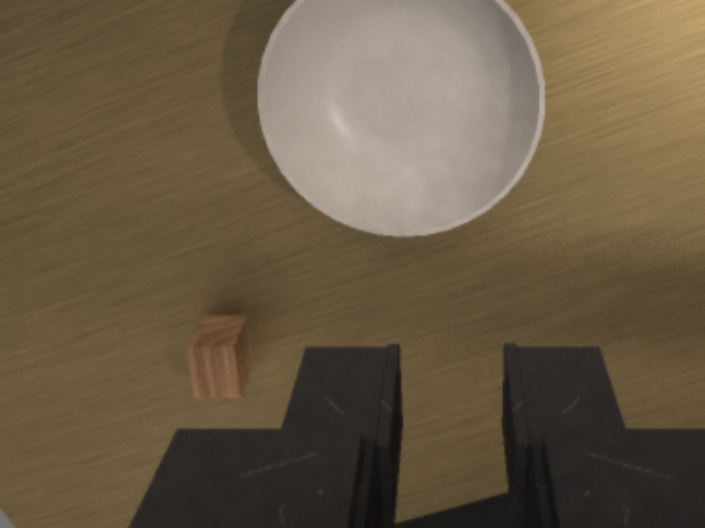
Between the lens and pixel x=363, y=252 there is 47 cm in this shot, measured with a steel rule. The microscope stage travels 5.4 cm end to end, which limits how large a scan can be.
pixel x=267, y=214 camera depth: 46.4 cm.
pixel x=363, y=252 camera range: 47 cm.
